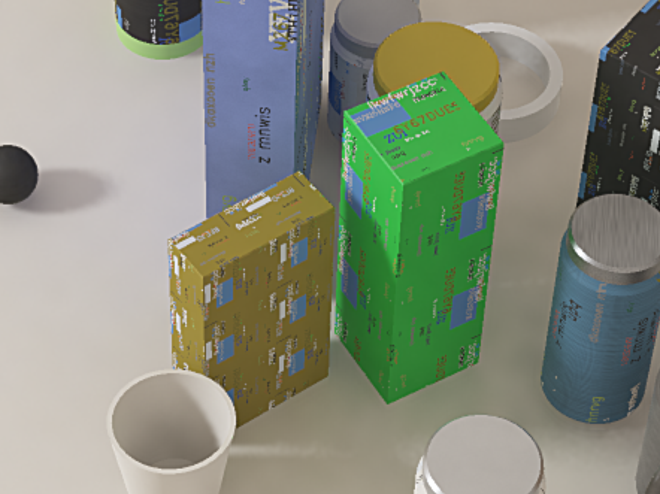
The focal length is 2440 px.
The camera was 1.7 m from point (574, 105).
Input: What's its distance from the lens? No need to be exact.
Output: 1.7 m
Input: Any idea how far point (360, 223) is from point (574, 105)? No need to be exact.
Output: 0.3 m
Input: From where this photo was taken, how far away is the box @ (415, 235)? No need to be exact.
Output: 1.4 m
